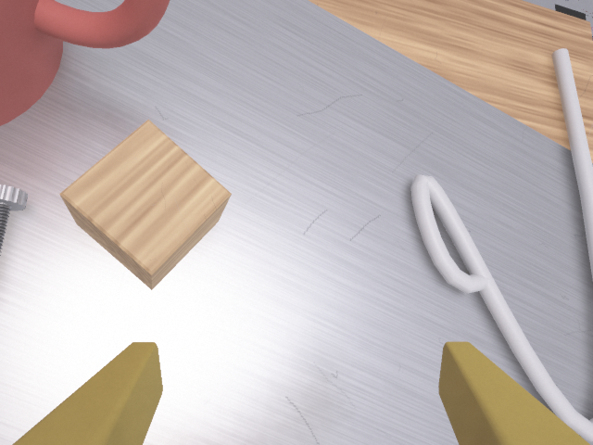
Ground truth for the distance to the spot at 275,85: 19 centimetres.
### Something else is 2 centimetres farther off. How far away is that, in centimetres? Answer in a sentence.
That would be 21 centimetres.

